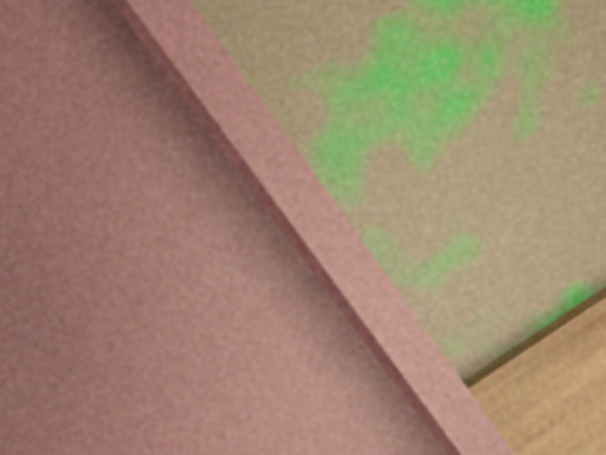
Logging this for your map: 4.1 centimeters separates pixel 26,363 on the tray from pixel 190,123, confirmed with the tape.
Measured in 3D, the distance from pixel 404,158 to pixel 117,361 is 5.3 centimeters.
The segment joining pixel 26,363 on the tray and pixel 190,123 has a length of 4.1 centimeters.
